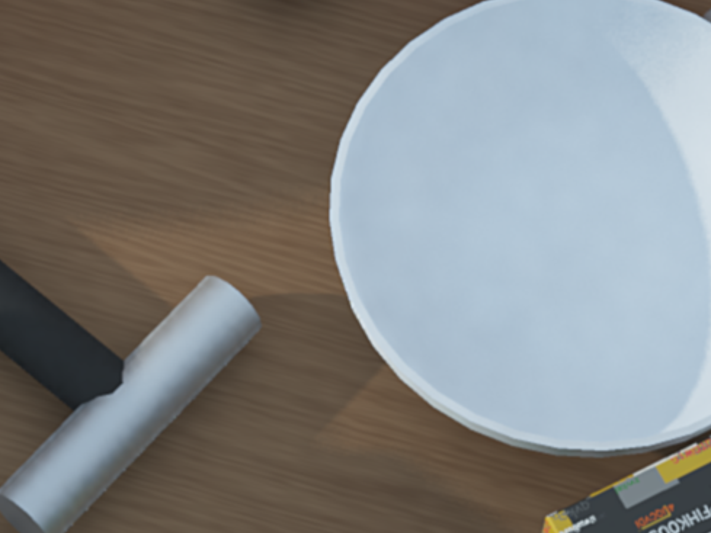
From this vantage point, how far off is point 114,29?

Around 1.54 m.

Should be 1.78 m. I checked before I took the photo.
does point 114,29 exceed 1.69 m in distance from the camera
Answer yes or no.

Yes.

